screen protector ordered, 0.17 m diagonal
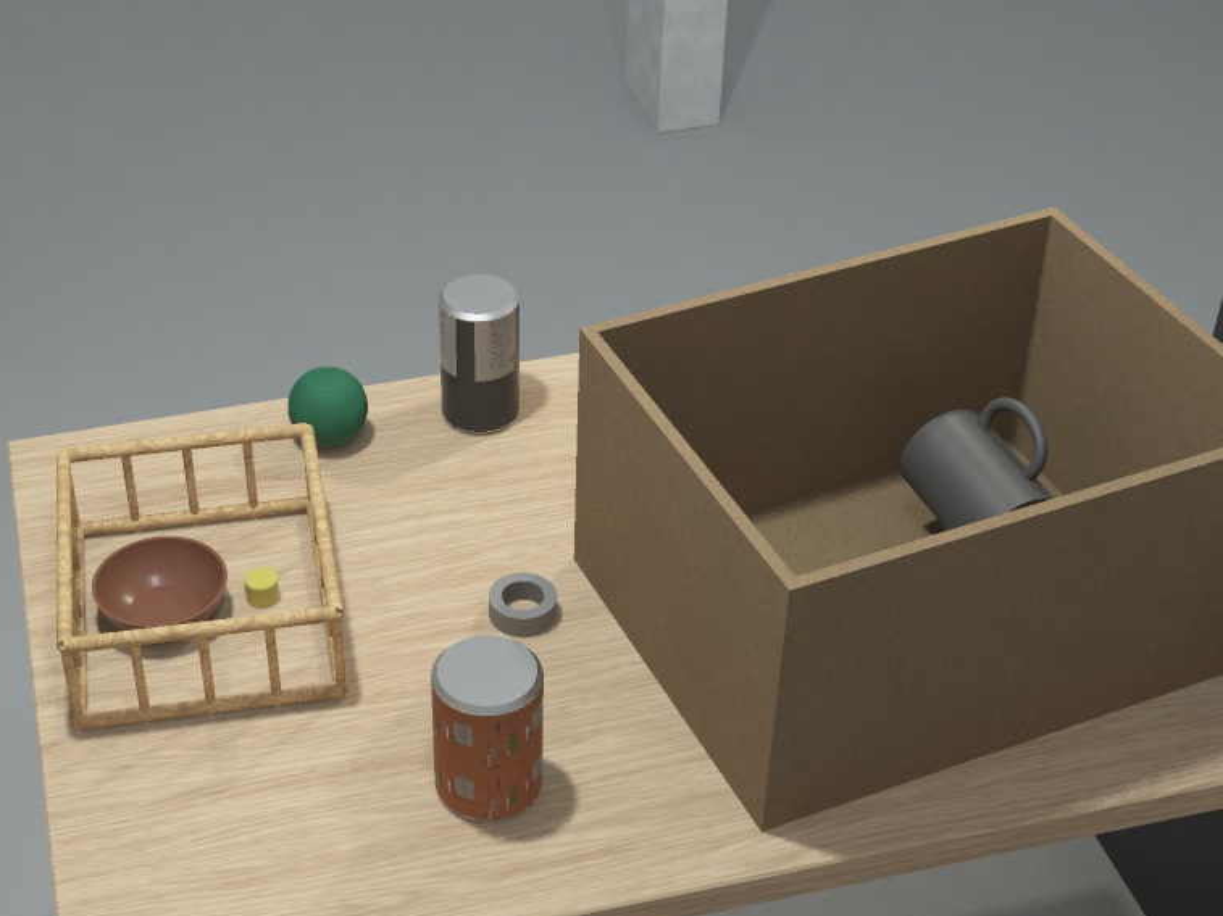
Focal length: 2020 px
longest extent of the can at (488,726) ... 0.13 m
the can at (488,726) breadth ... 0.07 m
